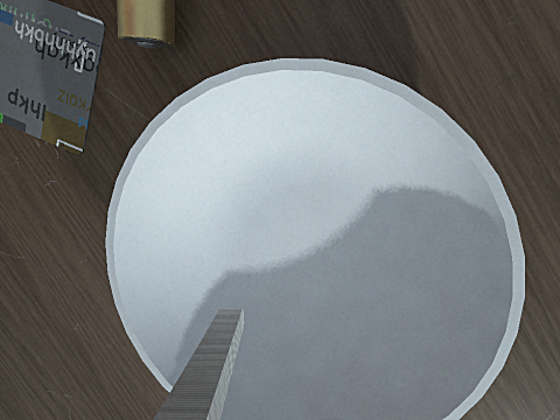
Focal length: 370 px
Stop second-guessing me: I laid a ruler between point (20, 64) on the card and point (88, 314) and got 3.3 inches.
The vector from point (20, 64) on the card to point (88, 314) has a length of 3.3 inches.
